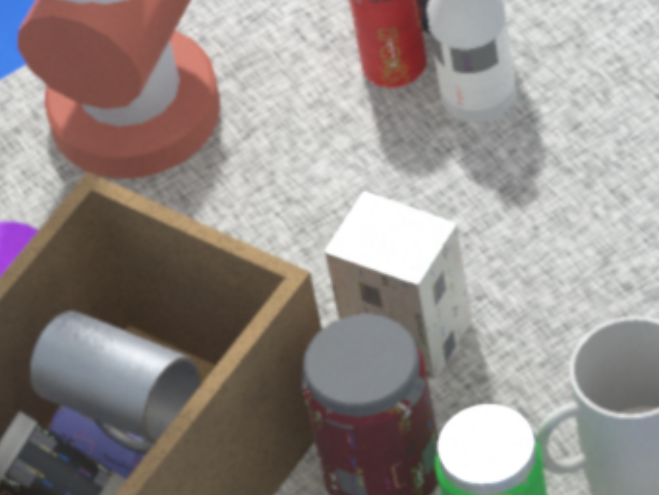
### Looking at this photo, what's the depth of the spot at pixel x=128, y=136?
Estimated at 317 cm.

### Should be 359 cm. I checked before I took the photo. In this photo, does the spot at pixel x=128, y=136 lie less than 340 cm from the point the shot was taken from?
No.

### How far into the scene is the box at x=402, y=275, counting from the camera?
That's 333 cm.

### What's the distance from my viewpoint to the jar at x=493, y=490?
Depth: 320 cm.

